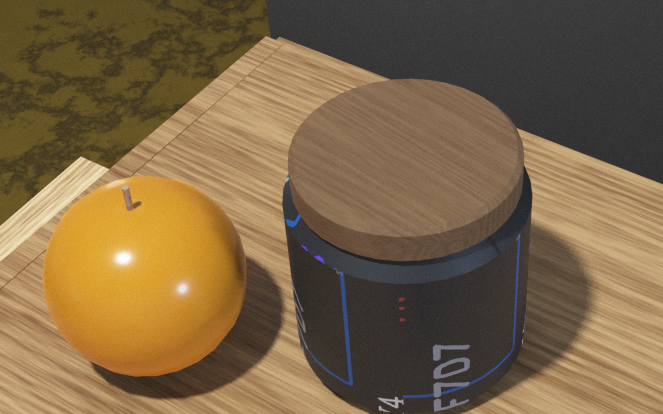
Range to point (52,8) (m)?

2.73 meters.

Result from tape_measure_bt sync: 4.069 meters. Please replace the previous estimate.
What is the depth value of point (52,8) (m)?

4.069 meters.

